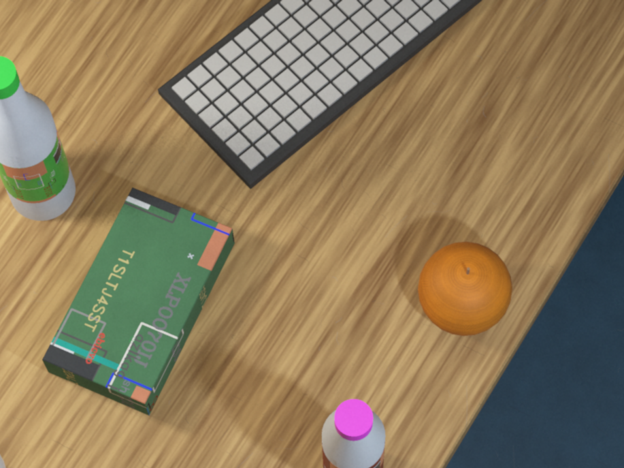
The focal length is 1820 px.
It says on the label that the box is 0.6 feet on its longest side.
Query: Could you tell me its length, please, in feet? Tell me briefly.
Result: Based on your figure, 0.6 feet.
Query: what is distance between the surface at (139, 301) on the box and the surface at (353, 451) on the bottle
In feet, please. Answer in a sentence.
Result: I get 0.9 feet.
